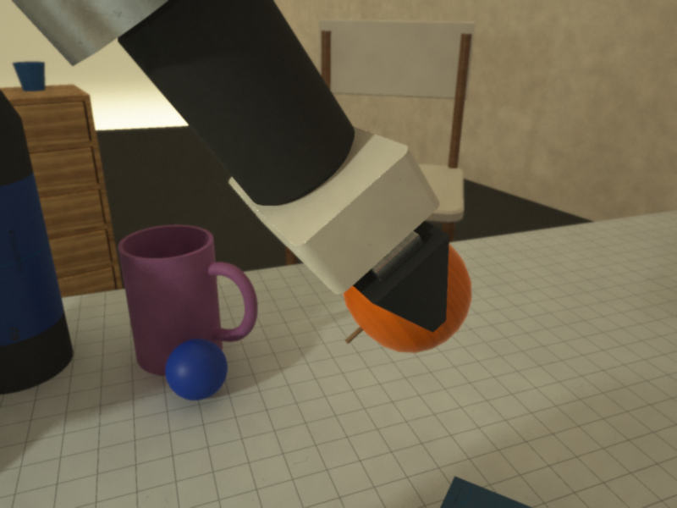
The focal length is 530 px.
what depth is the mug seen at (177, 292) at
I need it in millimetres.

380

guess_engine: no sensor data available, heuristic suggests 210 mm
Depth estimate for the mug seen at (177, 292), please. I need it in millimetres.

380

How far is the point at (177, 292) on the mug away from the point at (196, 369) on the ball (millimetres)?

58

